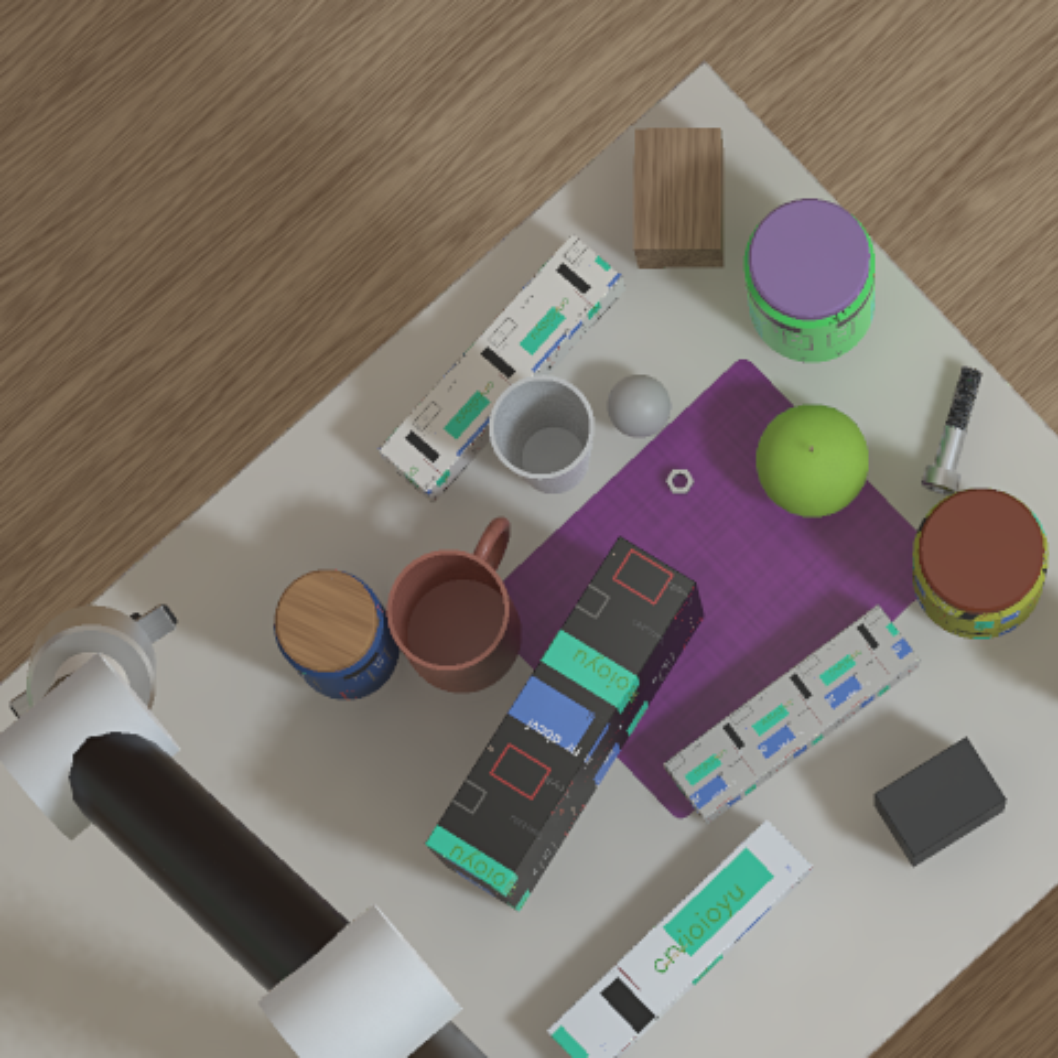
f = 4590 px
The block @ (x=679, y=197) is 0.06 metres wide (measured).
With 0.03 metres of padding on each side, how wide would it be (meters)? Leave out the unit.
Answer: 0.12
